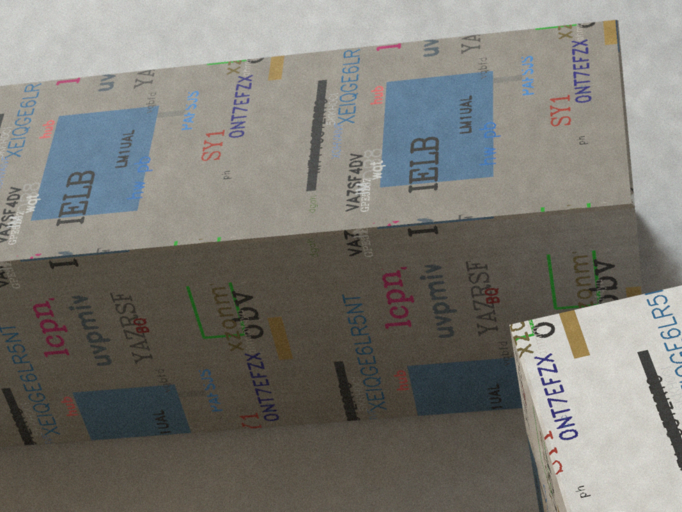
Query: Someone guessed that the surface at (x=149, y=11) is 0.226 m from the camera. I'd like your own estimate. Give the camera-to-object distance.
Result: The camera depth at the surface at (x=149, y=11) is 0.685 m.
